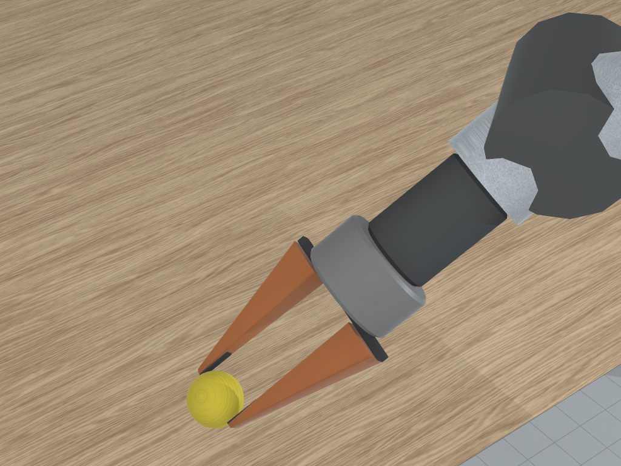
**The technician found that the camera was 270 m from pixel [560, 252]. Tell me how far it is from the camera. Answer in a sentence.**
270 m can't be right. It looks like about 265.2 centimeters.

